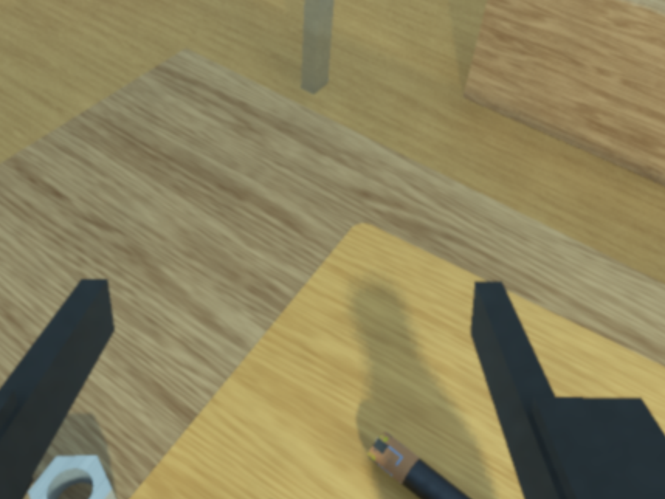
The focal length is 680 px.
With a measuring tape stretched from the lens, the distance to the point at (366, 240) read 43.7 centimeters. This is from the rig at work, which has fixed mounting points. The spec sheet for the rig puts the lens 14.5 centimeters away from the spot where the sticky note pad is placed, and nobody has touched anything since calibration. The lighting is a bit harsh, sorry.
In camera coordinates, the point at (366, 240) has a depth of 43.7 centimeters.
